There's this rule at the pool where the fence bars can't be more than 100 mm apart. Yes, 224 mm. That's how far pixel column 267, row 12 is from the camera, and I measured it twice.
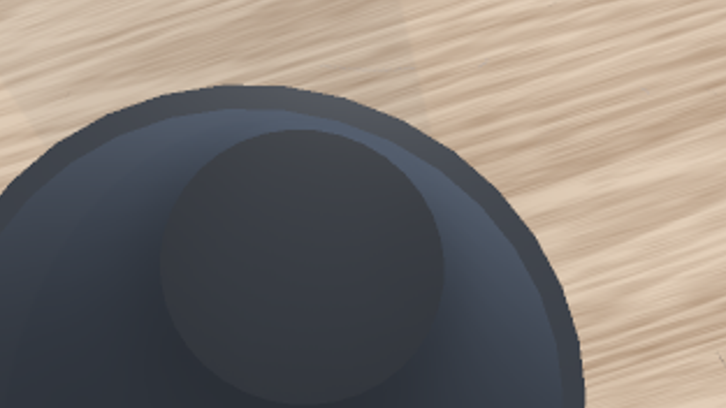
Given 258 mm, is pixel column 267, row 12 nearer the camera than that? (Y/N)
Y

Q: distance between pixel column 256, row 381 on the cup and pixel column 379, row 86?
Roughly 61 mm

